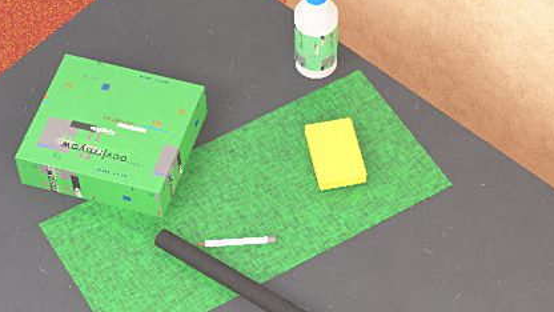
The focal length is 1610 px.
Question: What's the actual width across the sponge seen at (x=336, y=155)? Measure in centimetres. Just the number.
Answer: 6

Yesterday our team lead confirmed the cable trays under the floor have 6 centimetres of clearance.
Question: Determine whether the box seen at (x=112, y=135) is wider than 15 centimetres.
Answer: Yes

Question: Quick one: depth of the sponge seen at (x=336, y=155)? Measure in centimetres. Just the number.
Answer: 209

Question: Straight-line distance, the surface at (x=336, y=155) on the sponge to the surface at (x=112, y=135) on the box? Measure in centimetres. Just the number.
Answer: 29

